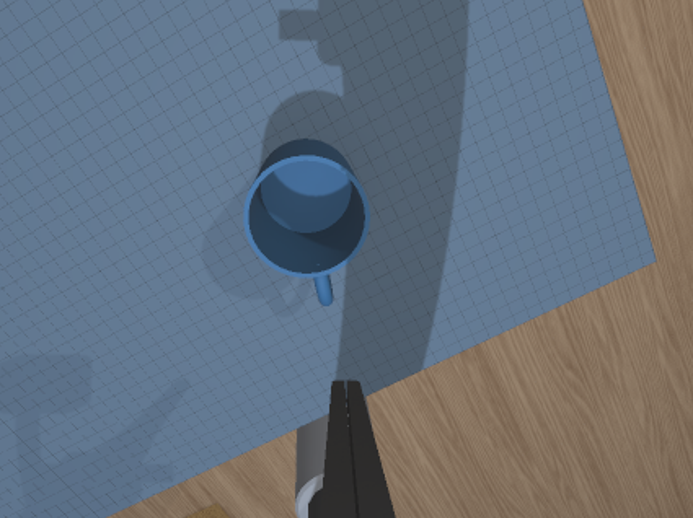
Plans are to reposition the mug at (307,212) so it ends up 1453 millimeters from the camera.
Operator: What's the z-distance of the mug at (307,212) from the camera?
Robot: 359 millimeters
